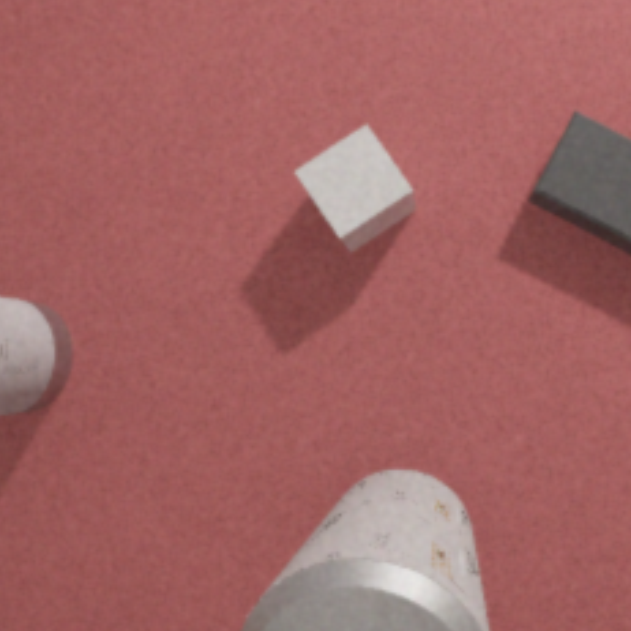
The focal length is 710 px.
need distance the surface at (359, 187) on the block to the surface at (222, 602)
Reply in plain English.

It's about 16.3 cm.

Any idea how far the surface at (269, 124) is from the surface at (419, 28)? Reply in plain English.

6.9 cm

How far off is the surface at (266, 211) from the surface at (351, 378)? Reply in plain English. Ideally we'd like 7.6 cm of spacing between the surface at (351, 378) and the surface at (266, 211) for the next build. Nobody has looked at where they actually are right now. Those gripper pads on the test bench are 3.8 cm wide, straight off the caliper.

Roughly 7.1 cm.

